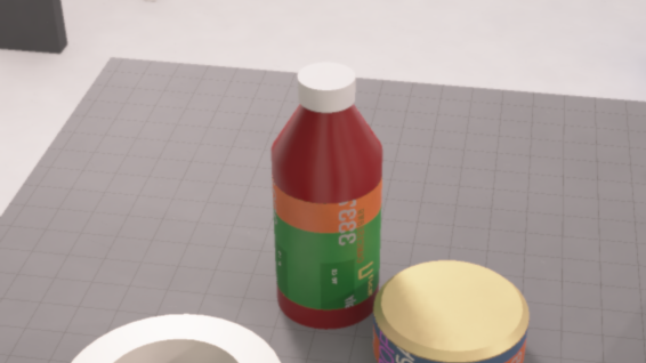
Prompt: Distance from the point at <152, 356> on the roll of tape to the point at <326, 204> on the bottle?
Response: The straight-line distance between the point at <326, 204> on the bottle and the point at <152, 356> on the roll of tape is 0.126 m.

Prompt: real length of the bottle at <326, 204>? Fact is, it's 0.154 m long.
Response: The span of the bottle at <326, 204> along its longest direction is 0.154 m.

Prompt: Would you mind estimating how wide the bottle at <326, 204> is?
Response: In reality, the bottle at <326, 204> is 0.059 m wide.

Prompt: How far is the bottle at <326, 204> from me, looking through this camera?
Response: The camera is separated from the bottle at <326, 204> by 0.603 m.

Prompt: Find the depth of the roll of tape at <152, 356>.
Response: Relative to the camera, the roll of tape at <152, 356> sits at a depth of 0.615 m.

